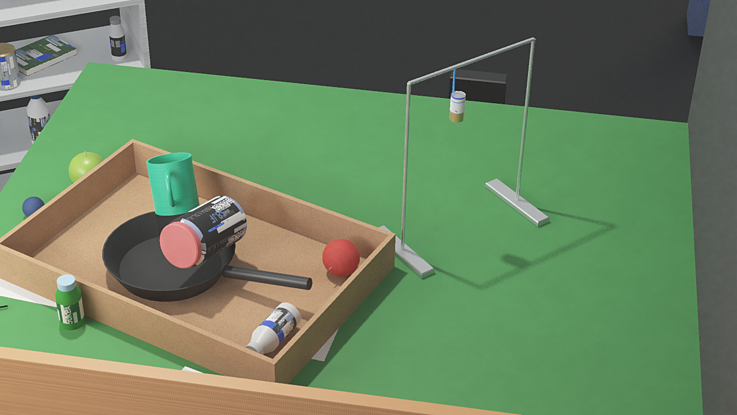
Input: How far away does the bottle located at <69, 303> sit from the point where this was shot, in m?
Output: 2.24
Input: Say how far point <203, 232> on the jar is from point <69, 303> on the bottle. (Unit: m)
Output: 0.26
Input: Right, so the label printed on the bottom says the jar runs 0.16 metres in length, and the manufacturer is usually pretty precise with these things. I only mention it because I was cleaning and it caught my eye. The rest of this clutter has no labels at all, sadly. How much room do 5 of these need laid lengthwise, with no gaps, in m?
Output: 0.8
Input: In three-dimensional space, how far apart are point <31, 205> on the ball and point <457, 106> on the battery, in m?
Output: 0.81
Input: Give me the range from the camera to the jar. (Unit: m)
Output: 2.21
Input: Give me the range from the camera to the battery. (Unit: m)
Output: 2.25
